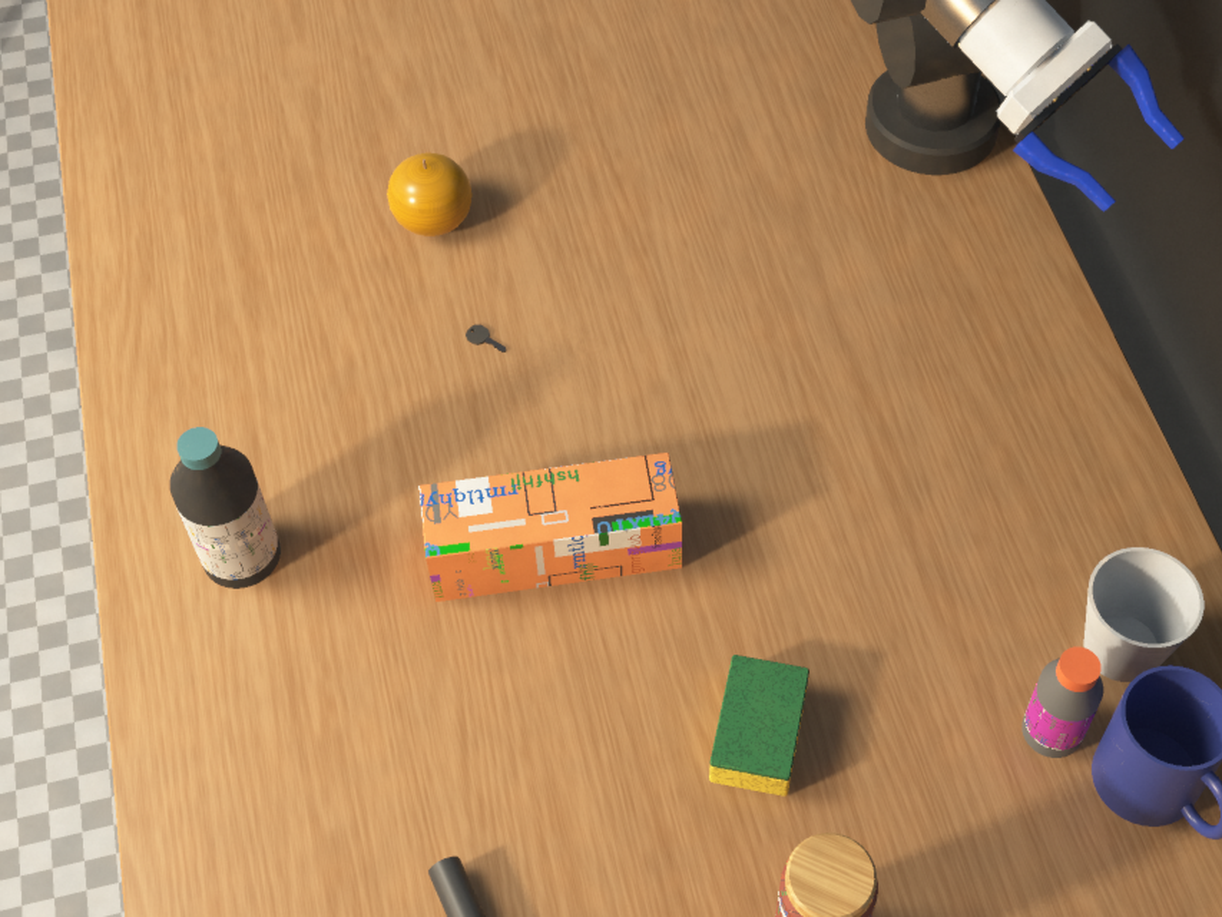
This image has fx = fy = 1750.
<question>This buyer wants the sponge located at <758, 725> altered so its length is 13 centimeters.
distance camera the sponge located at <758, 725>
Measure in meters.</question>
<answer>1.31</answer>
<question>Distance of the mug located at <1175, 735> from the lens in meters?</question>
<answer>1.34</answer>
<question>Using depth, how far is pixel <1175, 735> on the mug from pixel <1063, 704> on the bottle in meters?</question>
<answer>0.12</answer>
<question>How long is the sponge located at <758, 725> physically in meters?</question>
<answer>0.1</answer>
